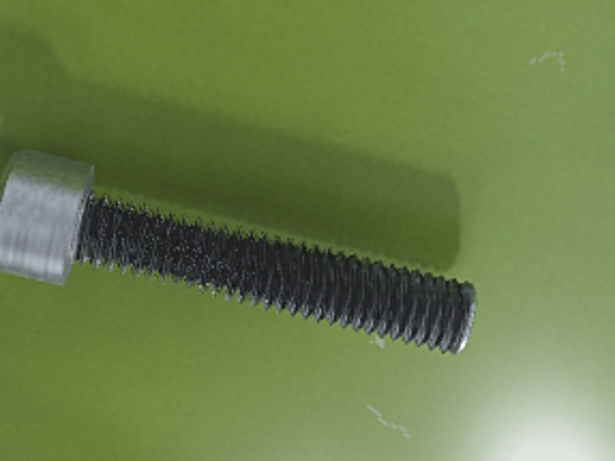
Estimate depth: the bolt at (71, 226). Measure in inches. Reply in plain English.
The camera sees the bolt at (71, 226) at a depth of 5.4 in.
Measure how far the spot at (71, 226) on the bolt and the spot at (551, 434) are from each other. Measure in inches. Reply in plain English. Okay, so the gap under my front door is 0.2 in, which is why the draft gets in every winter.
The 3D distance between the spot at (71, 226) on the bolt and the spot at (551, 434) comes to 3.1 in.
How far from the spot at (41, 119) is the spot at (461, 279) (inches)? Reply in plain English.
The distance from the spot at (461, 279) to the spot at (41, 119) is 2.3 in.
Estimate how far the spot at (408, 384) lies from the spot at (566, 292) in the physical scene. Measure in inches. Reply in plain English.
The 3D distance between the spot at (566, 292) and the spot at (408, 384) comes to 1.1 in.
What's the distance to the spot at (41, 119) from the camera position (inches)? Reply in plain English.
The distance between the lens and the spot at (41, 119) is 5.8 in.
